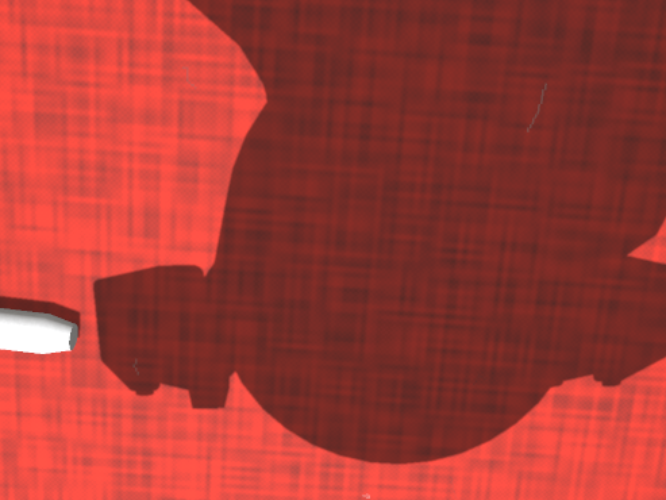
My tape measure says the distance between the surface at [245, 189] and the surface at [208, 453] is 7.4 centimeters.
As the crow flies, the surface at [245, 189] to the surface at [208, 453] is 7.4 centimeters.
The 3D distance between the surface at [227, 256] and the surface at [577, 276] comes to 9.1 centimeters.
